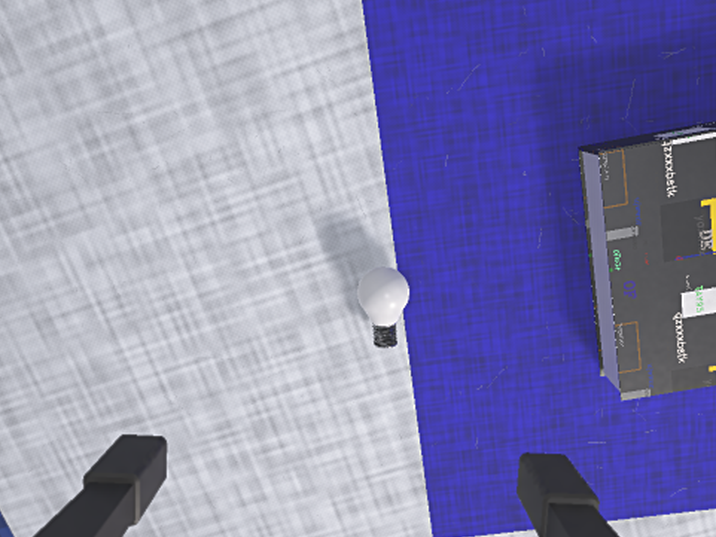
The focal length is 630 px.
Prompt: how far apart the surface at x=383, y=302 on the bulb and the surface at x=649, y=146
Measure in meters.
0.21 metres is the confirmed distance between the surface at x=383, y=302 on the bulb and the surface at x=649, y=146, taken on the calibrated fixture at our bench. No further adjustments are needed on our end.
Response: 0.21 metres.

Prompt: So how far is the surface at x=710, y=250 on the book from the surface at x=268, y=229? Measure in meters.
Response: Around 0.318 metres.

